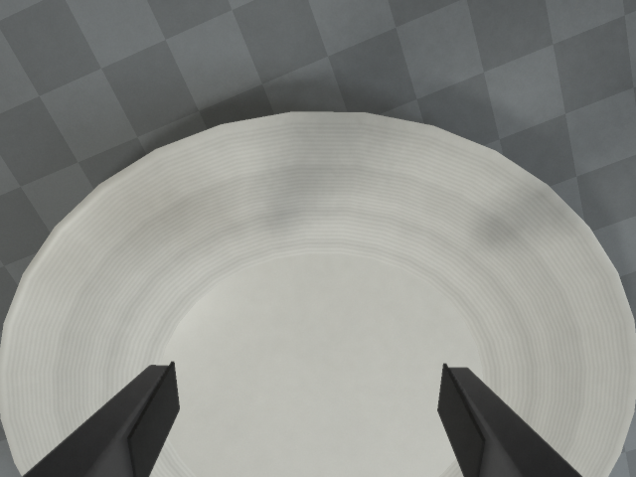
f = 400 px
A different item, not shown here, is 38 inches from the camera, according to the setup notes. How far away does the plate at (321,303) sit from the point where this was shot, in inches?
7

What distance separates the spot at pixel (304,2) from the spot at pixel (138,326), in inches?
5

